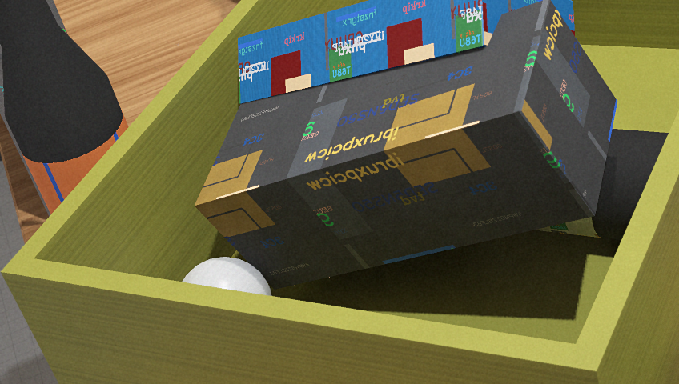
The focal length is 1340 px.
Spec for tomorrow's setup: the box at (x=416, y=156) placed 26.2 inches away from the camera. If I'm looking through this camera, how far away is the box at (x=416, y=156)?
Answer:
That's 25.1 inches.
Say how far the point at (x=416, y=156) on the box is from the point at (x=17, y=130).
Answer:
9 inches or so.
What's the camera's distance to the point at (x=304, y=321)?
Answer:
22.4 inches from the camera.
